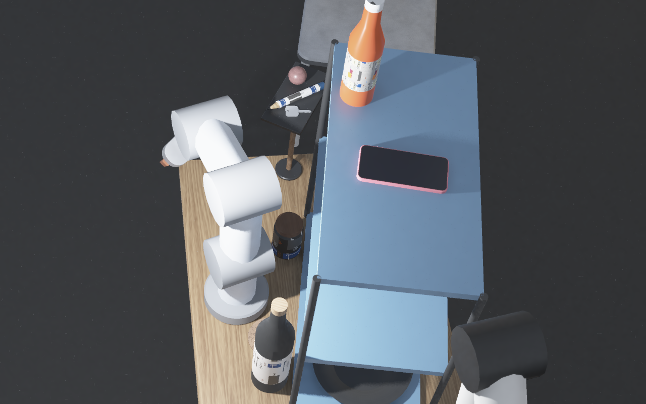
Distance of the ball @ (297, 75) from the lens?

That's 2.18 m.

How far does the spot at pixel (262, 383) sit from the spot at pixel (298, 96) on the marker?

About 0.61 m, straight-line.

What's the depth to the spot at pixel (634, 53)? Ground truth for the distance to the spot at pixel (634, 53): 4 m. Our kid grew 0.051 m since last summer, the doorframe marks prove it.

4 m, going by the figure you gave.

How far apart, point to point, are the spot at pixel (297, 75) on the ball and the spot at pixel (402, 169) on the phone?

It comes to 0.54 m.

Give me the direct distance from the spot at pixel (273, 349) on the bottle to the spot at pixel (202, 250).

I get 0.41 m.

